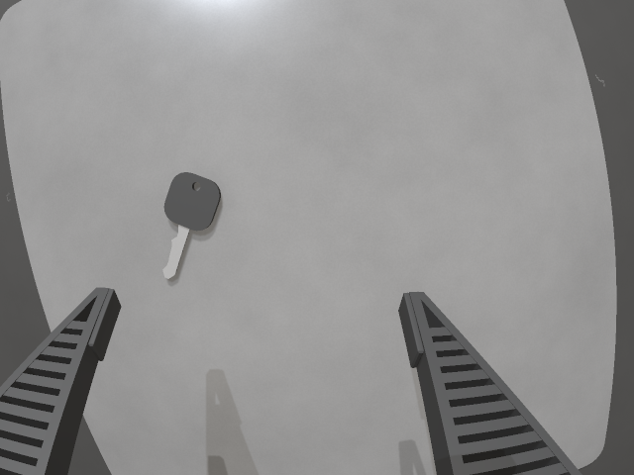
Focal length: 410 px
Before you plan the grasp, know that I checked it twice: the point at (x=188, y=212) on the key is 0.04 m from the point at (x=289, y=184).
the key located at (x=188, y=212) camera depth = 0.15 m
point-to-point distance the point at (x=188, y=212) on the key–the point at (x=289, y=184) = 0.04 m
